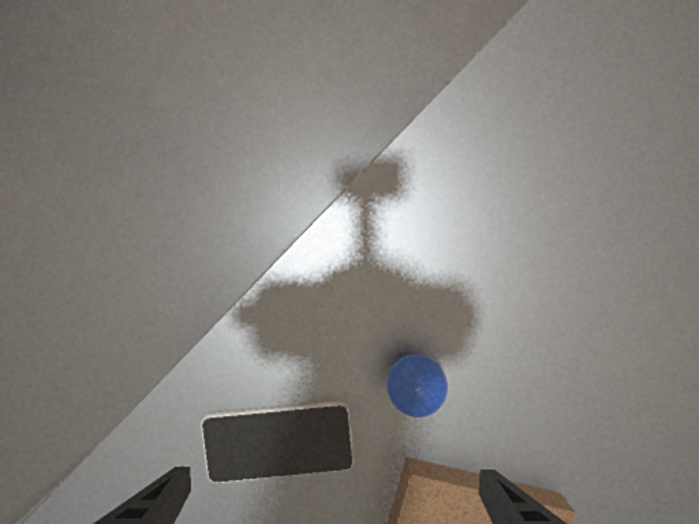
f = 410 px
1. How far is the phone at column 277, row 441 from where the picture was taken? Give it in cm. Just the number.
40.8
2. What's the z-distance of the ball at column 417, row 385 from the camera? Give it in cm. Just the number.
35.8
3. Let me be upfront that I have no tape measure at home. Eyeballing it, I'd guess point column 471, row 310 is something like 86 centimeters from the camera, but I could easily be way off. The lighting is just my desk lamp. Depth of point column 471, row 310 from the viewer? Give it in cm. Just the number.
40.8
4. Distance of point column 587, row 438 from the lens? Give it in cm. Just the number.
42.4
